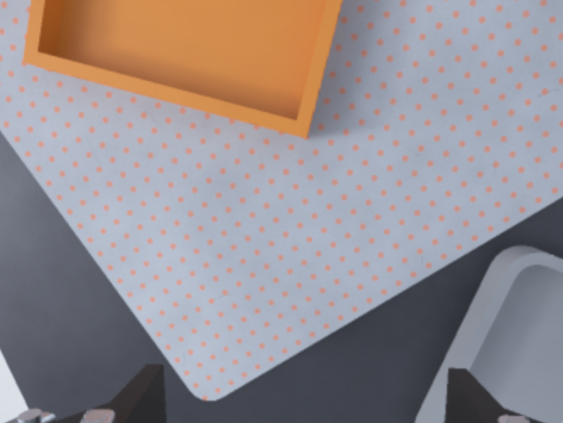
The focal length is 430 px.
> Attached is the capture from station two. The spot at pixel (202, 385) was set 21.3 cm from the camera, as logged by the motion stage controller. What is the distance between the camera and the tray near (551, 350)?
19.7 cm.
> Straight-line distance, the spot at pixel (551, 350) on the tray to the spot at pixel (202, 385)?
17 cm.
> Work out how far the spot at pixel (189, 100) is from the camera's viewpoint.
18.1 cm.
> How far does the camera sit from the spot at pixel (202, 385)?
21.3 cm.
